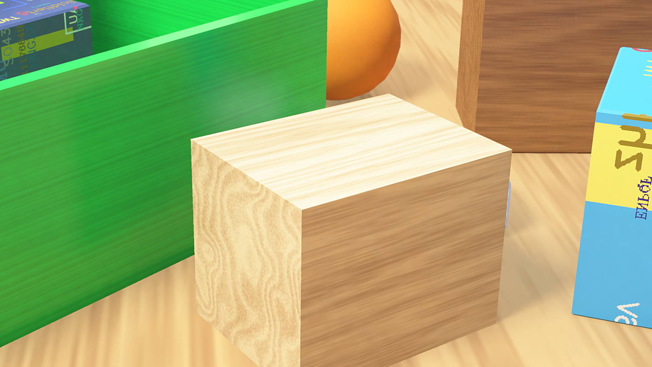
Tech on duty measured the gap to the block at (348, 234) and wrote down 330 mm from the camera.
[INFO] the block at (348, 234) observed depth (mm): 330
